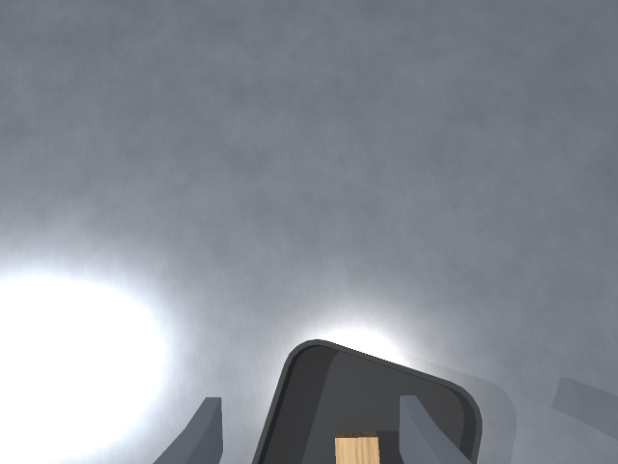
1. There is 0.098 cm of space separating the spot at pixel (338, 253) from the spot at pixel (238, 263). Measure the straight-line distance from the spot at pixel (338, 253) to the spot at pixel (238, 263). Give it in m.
That 0.098 cm doesn't fit this picture. I'd estimate 0.098 meters.
